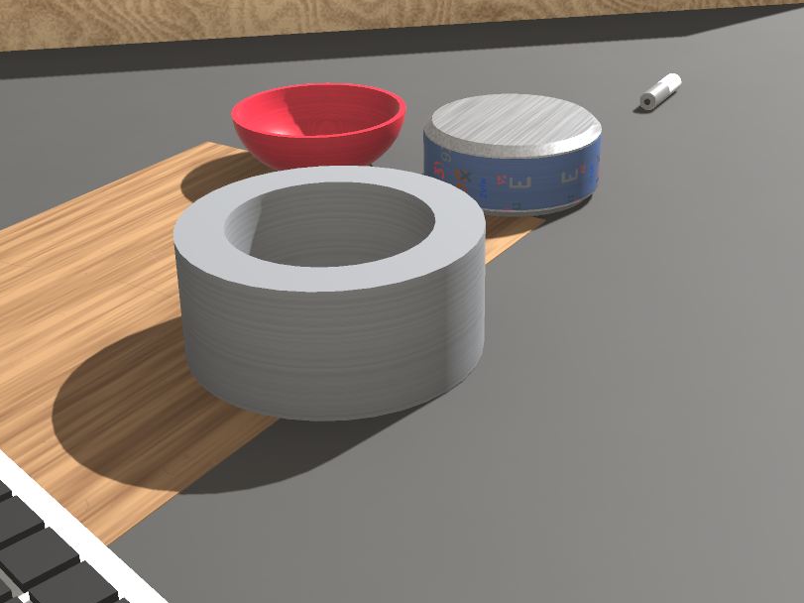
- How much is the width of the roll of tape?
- around 4.1 in
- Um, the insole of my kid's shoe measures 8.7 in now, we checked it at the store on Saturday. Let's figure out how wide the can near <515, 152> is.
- around 3.2 in
